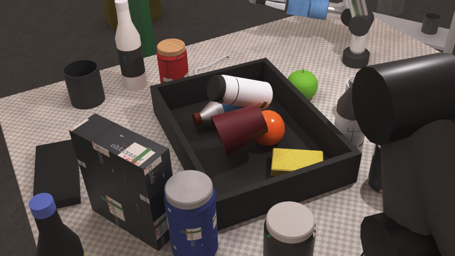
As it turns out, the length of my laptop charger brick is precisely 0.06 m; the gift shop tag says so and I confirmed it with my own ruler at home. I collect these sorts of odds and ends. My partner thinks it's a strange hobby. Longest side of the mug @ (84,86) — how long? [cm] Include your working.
Distance ~ 117.1 cm
Edges: (78, 60), (90, 108)
Size in pixels = sqrt((90 - 78)**2 + (108 - 60)**2) = 49 px
Focal length ~ 480 px
Actual size = distance * size in pixels / focal length = 117.1 * 49 / 480 = 12.0 cm
